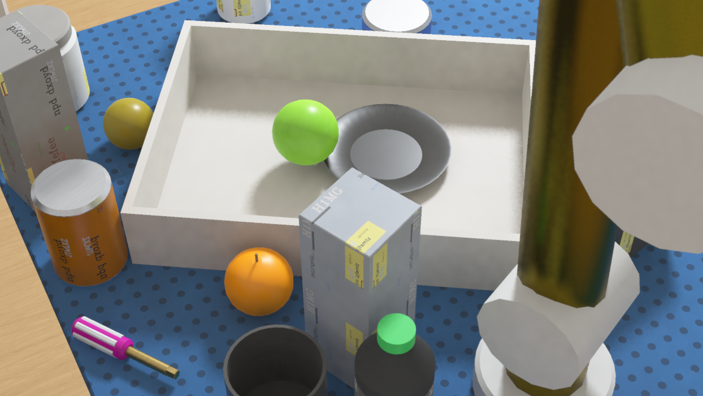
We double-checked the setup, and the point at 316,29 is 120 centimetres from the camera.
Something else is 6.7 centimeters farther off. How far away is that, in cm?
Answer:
126.7 centimeters
